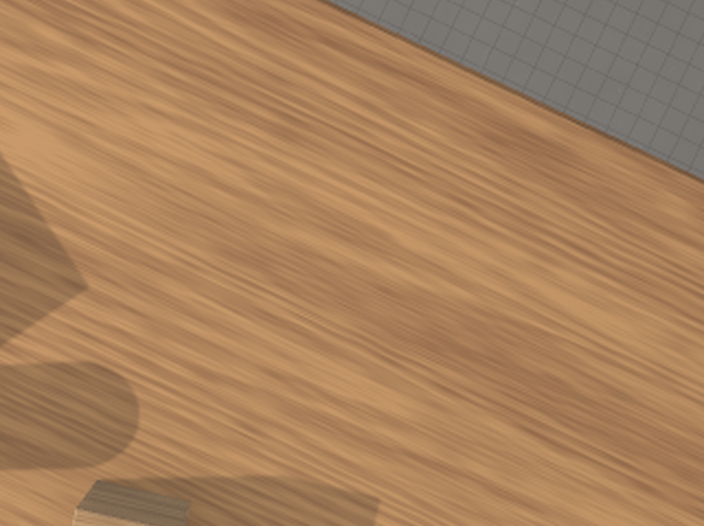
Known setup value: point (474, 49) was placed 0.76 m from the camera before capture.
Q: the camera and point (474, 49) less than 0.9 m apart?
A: yes
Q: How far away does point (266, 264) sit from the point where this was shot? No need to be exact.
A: 0.19 m
